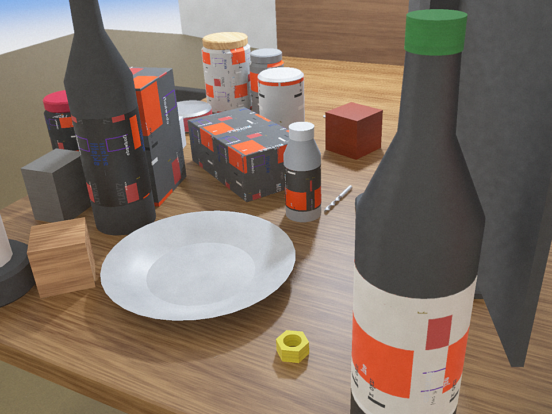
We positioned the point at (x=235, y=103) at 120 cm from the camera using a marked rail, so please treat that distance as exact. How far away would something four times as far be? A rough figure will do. 480 cm
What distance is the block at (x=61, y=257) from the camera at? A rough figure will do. 66 cm
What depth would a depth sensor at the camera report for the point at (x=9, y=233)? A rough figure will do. 81 cm
